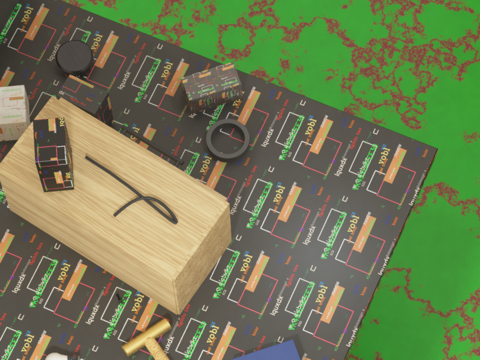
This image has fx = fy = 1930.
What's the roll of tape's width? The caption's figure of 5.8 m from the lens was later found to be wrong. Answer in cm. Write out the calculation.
Depth: about 427.7 cm
Endpoints: (206, 140), (249, 140)
Span in pixels = 249 - 206 = 43 px
True span = depth * span in pixels / focal length = 427.7 * 43 / 1930 = 9.5 cm
